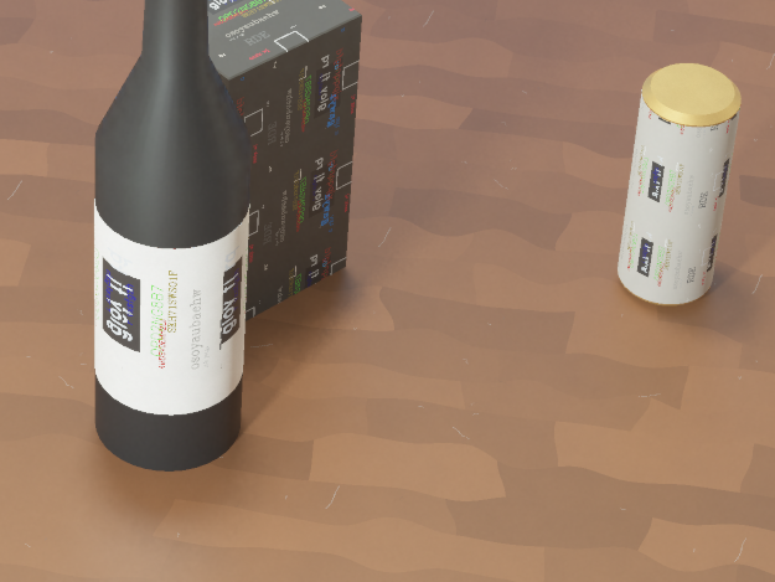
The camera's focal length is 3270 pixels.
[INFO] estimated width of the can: 0.05 m.
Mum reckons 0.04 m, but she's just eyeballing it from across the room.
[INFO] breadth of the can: 0.05 m.
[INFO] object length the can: 0.14 m.
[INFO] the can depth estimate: 1.74 m.
